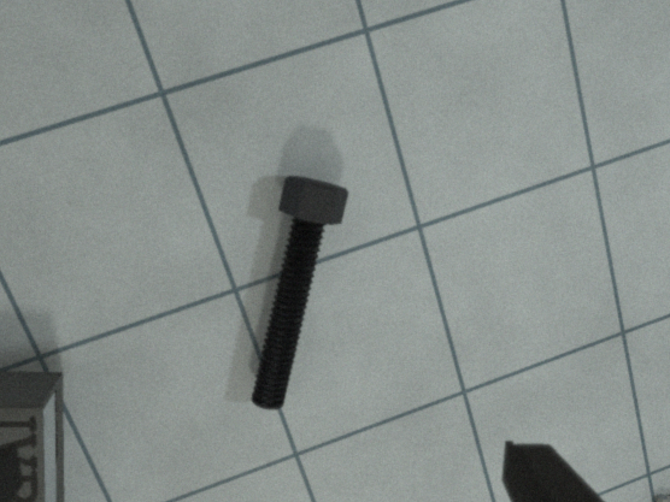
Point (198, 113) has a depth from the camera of 0.16 m.
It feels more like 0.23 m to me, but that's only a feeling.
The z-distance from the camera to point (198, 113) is 0.16 m.
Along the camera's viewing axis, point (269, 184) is 0.17 m out.
